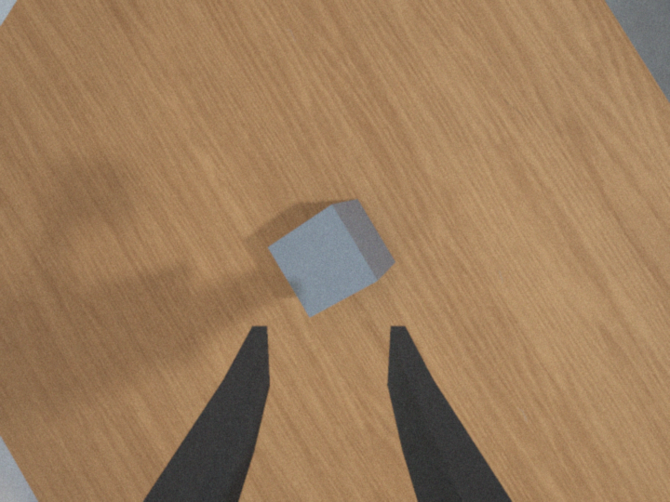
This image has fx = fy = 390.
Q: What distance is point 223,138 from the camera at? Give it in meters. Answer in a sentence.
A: The depth of point 223,138 is 0.282 metres.
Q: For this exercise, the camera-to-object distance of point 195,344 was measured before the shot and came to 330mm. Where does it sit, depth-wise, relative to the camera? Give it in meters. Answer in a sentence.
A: Point 195,344 is at a depth of 0.33 metres.
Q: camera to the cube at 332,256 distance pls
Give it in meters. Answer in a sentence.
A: The cube at 332,256 is at a depth of 0.219 metres.
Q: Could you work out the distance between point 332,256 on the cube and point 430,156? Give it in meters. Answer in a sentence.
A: The vector from point 332,256 on the cube to point 430,156 has a length of 0.086 metres.
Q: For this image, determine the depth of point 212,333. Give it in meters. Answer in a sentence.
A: The camera depth at point 212,333 is 0.322 metres.
